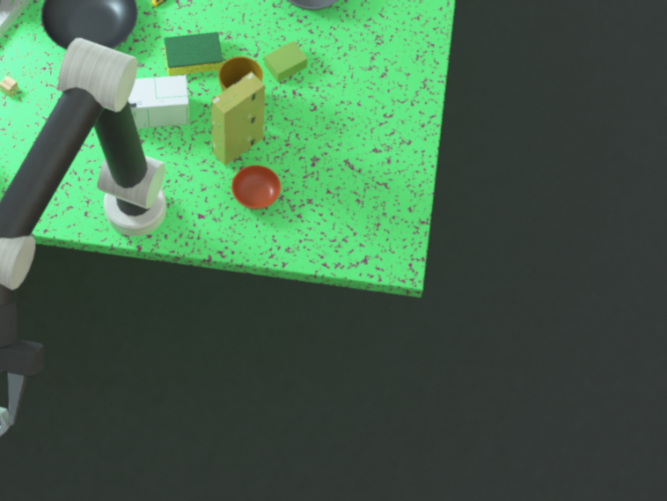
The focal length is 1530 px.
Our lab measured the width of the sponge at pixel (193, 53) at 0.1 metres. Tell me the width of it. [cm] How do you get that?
Real size = 10.0 cm (given)
Answer: 10.0 cm
